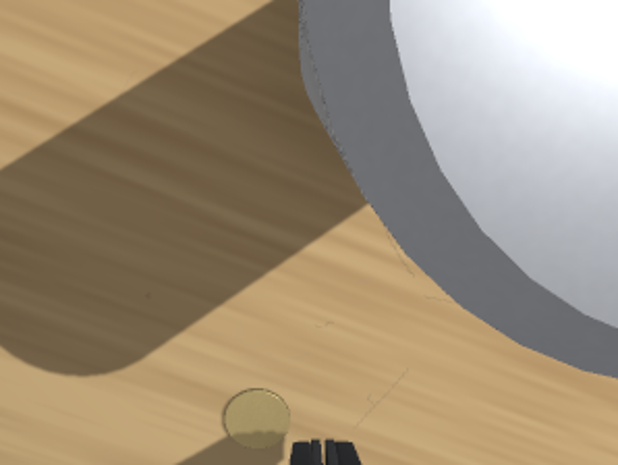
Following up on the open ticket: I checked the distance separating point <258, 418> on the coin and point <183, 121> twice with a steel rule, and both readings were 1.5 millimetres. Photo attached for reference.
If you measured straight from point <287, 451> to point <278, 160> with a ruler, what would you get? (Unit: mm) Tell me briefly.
Around 87 millimetres.
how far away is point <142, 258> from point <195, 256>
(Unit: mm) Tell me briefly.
About 15 millimetres, straight-line.
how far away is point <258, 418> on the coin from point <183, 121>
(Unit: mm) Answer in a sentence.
About 87 millimetres, going by the photo. Is 1.5 millimetres a typo?
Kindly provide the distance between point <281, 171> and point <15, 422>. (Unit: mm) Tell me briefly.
Estimated: 110 millimetres.
